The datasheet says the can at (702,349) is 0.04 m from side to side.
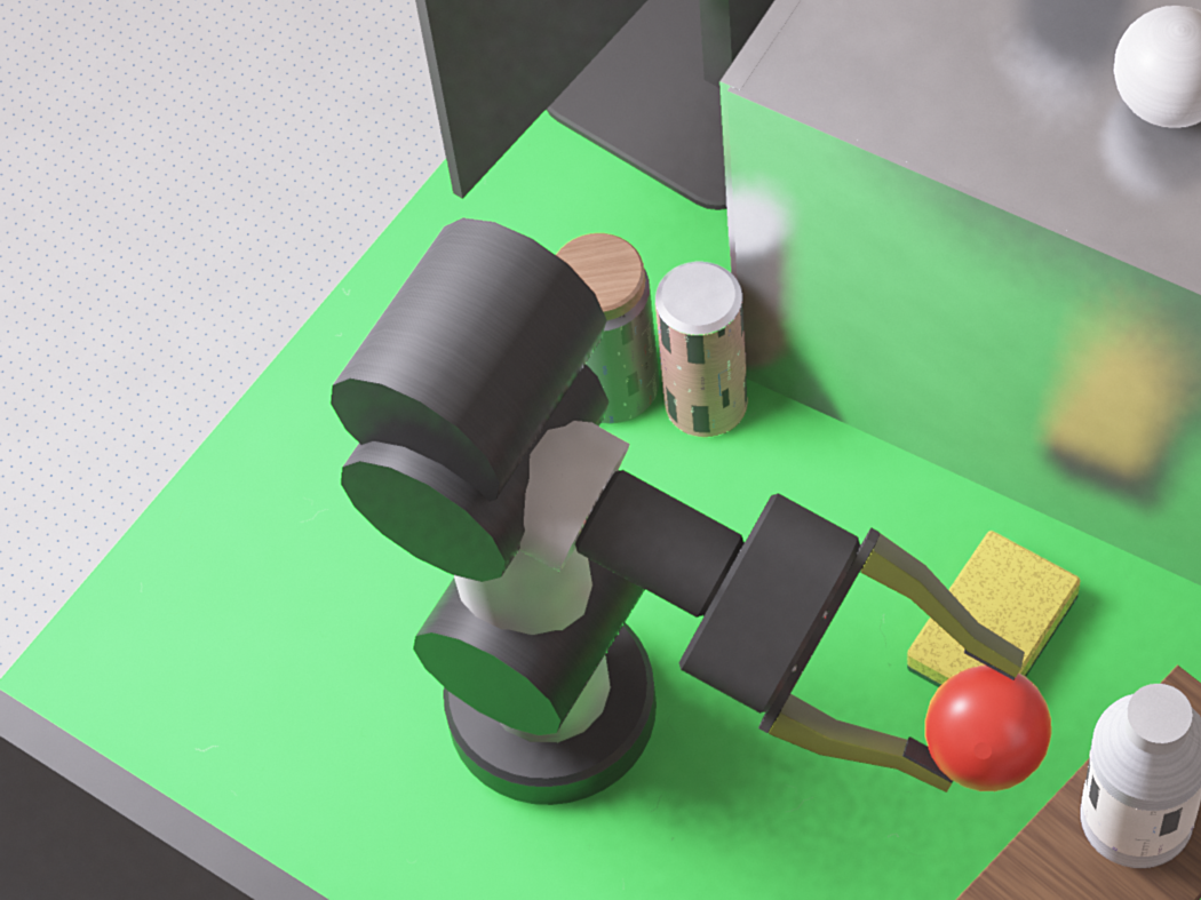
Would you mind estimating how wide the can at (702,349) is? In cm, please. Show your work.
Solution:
Actual size = 4.0 cm (as stated)
There's nothing to calculate: the width is 4.0 cm.
